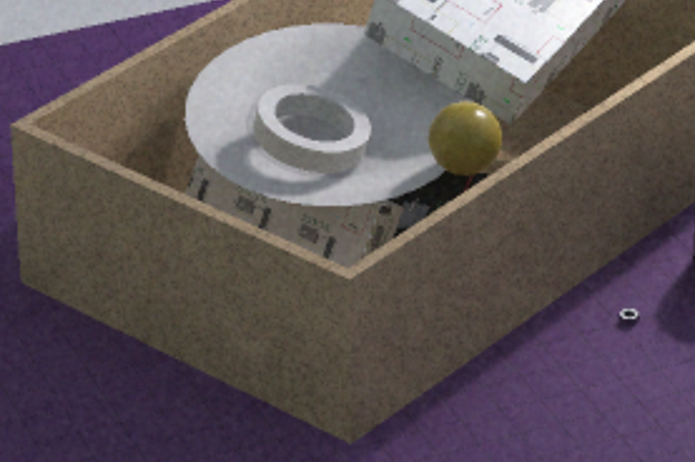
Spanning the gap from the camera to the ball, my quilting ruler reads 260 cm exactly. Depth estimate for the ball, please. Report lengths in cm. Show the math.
Distance from the camera ≈ 260.0 cm (your figure)
No estimate is needed, so the answer is 260.0 cm.
